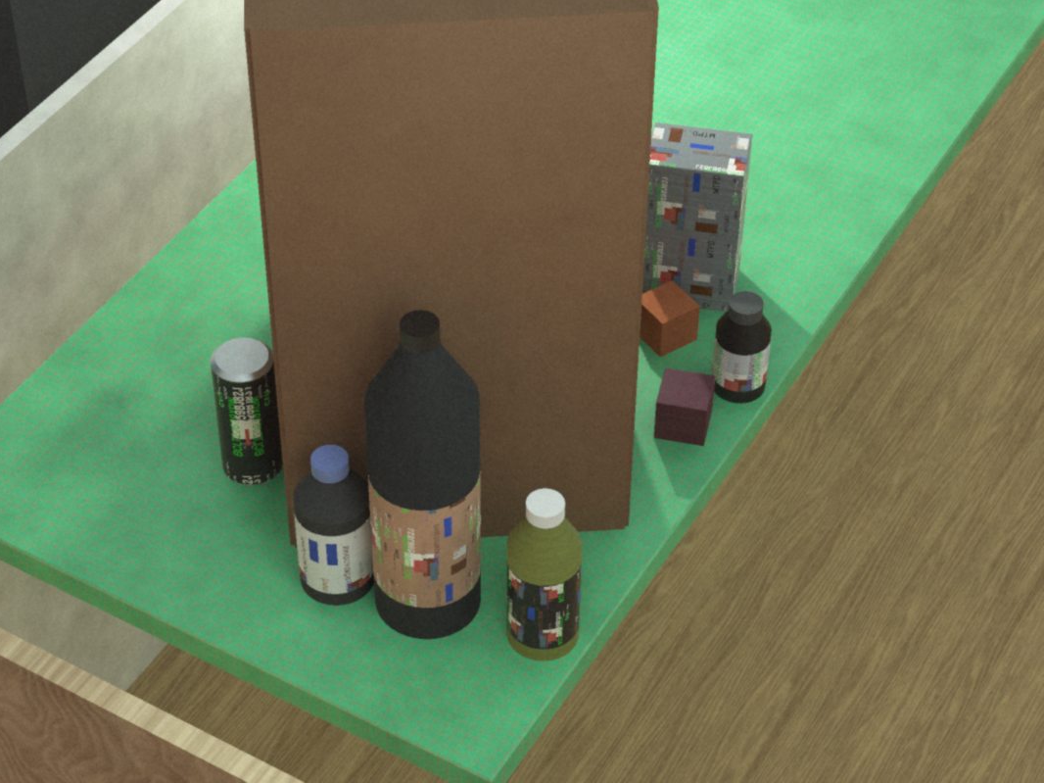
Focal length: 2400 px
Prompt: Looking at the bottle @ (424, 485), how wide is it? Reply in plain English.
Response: The bottle @ (424, 485): about 0.09 m.

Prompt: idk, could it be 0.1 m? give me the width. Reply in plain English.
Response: Around 0.09 m, I'd say.

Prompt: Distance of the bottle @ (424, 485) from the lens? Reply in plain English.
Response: Approximately 1.83 m.

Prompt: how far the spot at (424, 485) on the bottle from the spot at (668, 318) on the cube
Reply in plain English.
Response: It's about 0.42 m.

